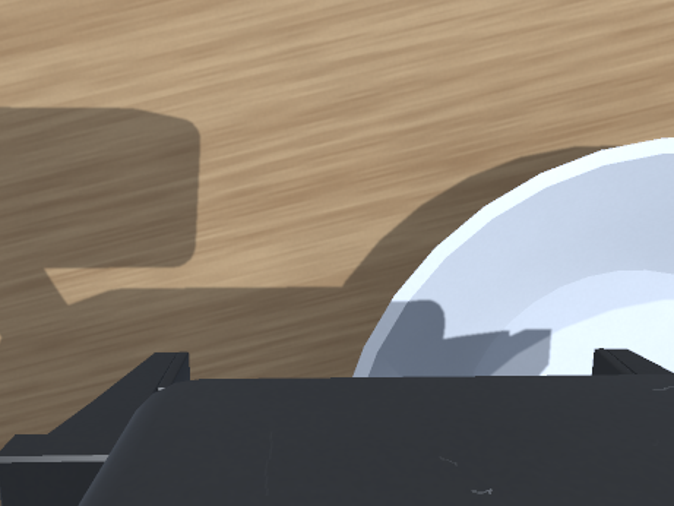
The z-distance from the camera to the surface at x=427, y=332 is 5 inches.
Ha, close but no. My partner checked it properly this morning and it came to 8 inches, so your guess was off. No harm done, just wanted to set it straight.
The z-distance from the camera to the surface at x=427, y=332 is 8 inches.
